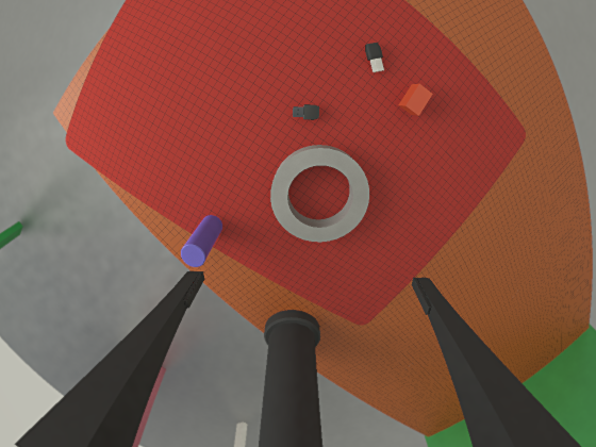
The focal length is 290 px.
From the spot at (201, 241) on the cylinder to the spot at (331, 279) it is 19.3 cm.
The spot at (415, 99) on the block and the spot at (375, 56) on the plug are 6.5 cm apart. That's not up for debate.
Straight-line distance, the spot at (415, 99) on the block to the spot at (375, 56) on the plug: 6.5 cm.
